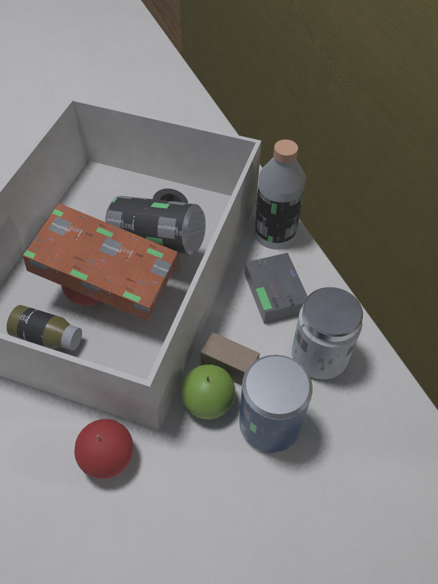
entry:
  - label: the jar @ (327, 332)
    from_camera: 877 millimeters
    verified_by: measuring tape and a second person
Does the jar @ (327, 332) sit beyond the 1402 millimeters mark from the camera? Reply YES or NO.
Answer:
NO
